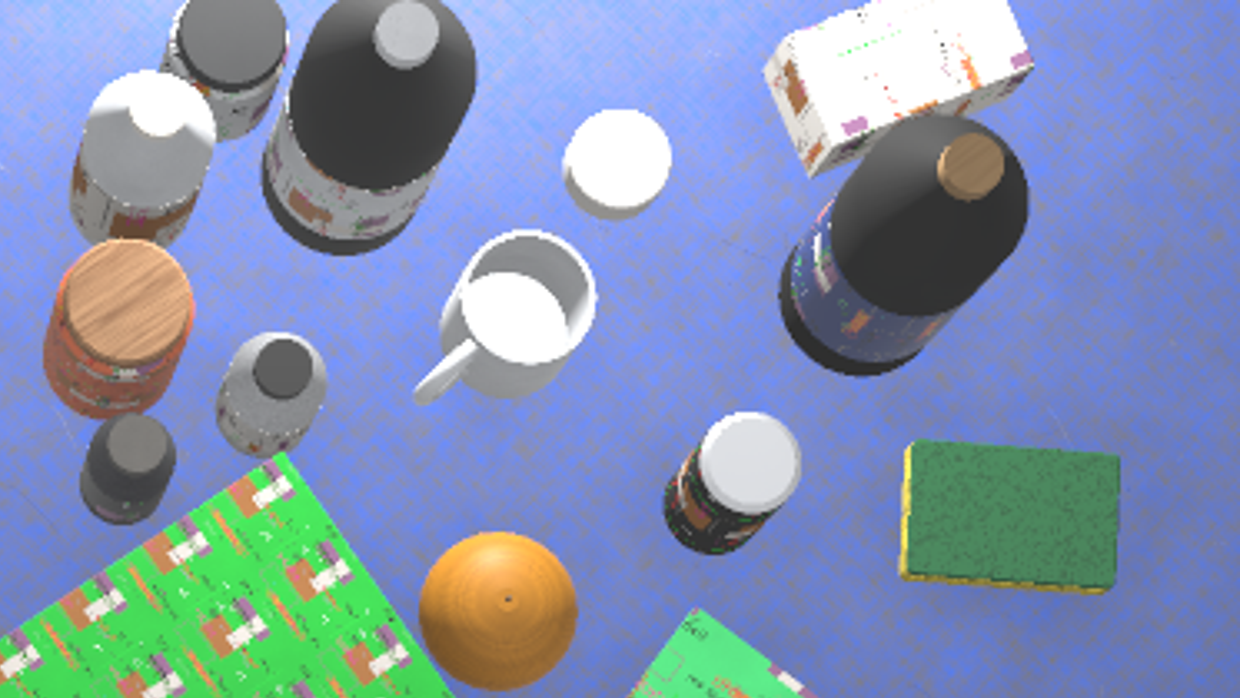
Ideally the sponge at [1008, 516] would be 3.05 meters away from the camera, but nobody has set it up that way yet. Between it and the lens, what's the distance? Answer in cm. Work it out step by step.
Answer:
Physical size ≈ 11.6 cm
Edge pixels: (901, 508), (1116, 525)
Size in pixels = sqrt((1116 - 901)^2 + (525 - 508)^2) = 216 px
Focal length ≈ 6590 px
Depth = focal length * physical size / size in pixels = 6590 * 11.6 / 216 = 353.9 cm
